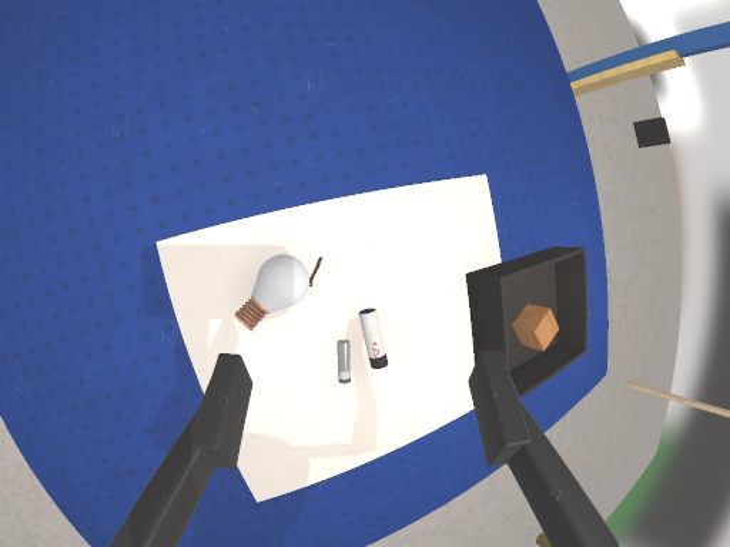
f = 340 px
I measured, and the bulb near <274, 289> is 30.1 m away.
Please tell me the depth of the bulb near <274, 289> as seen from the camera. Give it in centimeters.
About 30.1 centimetres, going by the photo. Is 30.1 m a typo?

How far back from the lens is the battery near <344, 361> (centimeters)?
Around 37.2 centimetres

